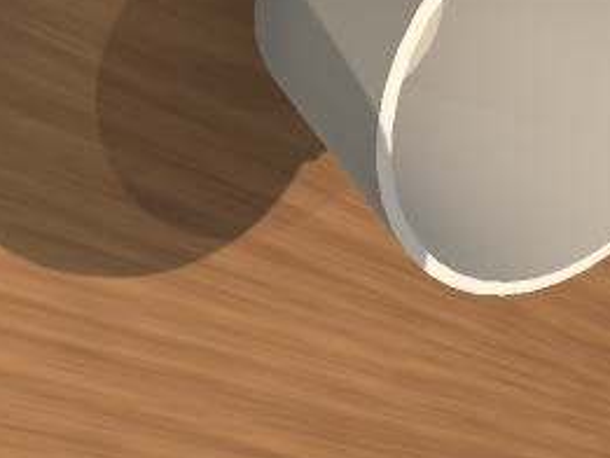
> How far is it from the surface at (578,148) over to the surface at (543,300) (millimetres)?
Just about 124 mm.
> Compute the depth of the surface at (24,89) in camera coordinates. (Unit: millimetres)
The depth is 211 mm.
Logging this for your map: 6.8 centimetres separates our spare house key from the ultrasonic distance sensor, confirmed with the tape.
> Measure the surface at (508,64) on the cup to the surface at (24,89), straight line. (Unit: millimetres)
Close to 121 mm.
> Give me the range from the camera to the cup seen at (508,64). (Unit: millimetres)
Close to 231 mm.
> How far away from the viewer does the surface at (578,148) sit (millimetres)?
I'd say 212 mm.
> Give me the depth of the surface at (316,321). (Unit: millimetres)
Looks like 283 mm.
